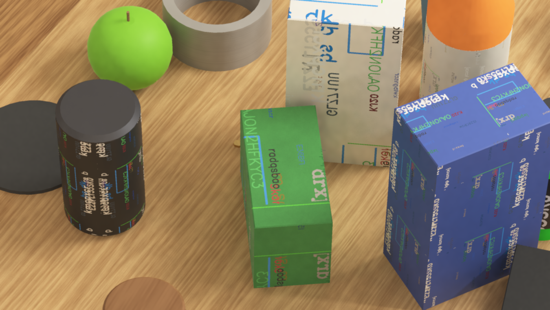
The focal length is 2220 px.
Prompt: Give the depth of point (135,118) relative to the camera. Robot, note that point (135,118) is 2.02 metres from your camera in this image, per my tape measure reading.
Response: 2.02 metres

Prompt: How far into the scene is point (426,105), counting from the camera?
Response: About 1.95 metres

